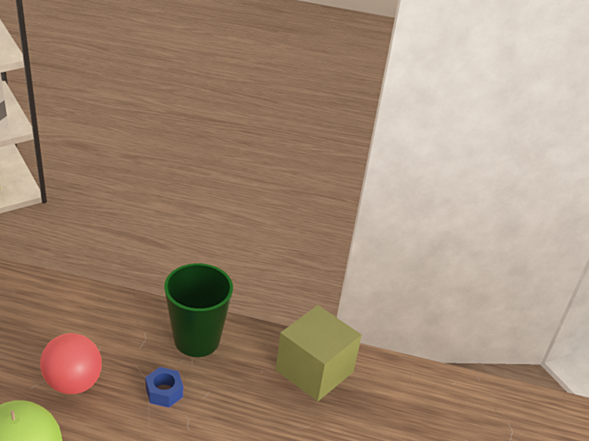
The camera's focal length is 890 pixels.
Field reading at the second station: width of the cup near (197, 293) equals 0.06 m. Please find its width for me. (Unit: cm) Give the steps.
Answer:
True size = 6.0 cm (as stated)
No estimate is needed, so the answer is 6.0 cm.
